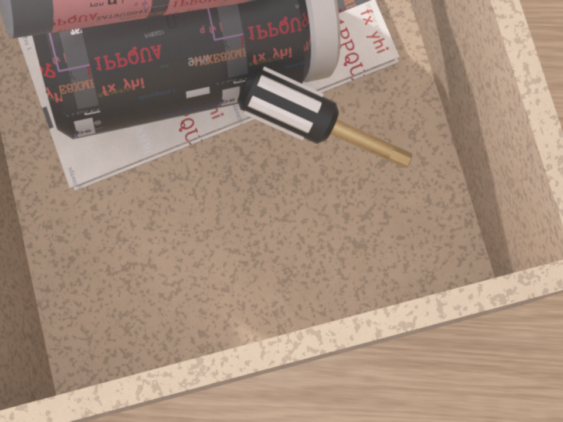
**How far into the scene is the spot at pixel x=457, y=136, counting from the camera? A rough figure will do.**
18 inches

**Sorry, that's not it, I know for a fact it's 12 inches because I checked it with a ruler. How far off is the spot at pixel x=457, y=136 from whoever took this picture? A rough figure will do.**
12 inches

